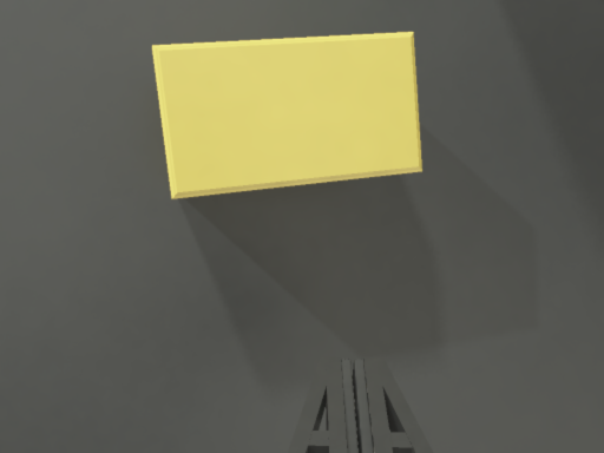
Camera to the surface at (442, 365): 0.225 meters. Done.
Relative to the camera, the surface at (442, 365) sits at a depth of 0.225 meters.
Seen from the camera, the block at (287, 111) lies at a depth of 0.144 meters.
